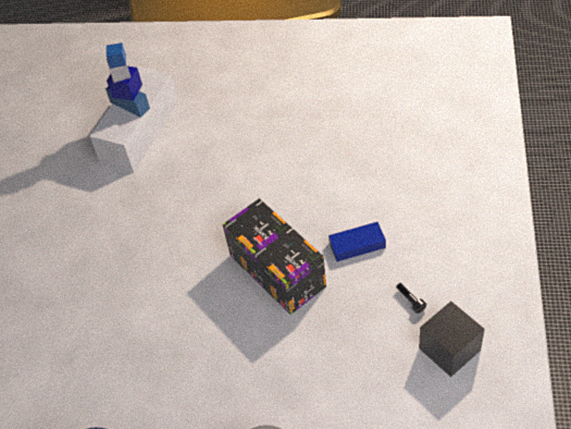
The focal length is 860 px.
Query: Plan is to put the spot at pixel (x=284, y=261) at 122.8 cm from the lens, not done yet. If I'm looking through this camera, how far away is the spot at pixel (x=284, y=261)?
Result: 109.9 cm
